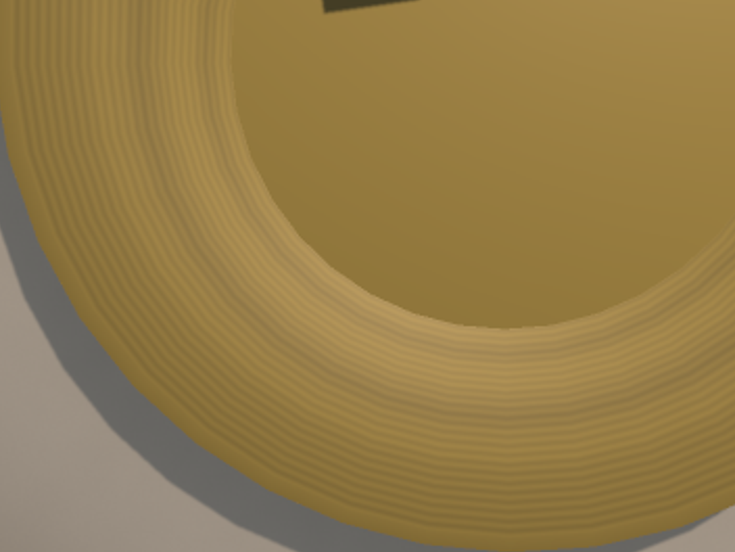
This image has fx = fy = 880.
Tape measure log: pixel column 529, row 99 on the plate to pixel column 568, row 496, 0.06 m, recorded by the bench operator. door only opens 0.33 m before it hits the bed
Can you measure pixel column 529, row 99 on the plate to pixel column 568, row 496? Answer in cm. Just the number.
6

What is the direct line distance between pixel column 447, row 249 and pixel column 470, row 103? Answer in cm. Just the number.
2.3

